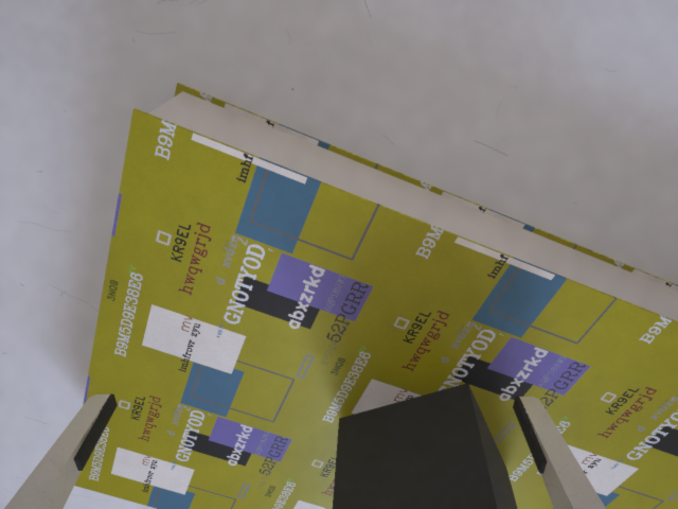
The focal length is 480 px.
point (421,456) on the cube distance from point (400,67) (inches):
4
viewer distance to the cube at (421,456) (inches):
5
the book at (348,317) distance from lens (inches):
5
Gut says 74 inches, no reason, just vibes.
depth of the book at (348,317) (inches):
5
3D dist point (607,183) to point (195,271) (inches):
5
